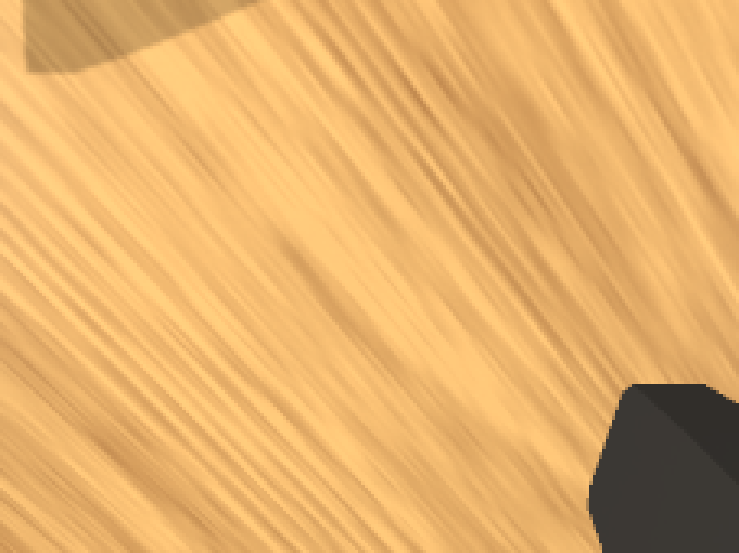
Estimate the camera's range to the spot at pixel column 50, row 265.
126 mm
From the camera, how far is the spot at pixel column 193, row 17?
112 mm
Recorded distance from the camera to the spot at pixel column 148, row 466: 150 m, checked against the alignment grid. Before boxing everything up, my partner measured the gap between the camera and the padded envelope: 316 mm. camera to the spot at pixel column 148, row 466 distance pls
About 148 mm, going by the photo. Is 150 m a typo?
